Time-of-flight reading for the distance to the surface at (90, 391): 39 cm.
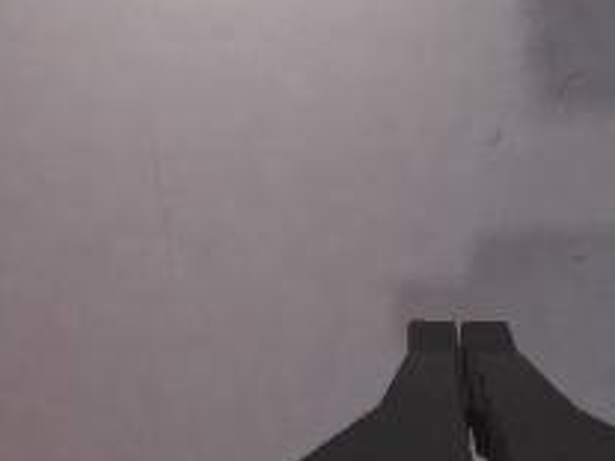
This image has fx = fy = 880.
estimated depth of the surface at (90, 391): 39 cm
